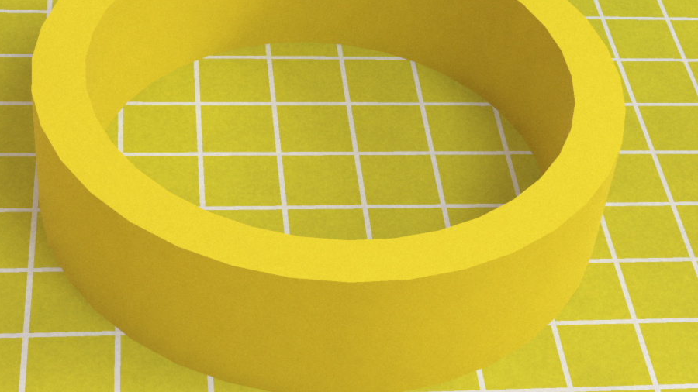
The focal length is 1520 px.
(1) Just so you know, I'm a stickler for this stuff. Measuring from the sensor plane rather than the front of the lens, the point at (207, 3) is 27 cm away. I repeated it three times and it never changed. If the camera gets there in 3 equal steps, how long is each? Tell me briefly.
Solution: That would be 9 cm.
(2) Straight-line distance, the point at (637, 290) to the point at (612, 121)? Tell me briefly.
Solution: Straight line: 2.9 cm.
